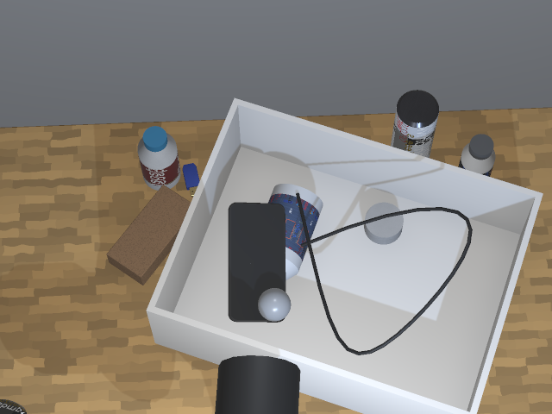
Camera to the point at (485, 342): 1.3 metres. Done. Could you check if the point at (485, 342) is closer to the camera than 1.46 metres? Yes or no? yes
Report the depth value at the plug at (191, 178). 1.37 metres
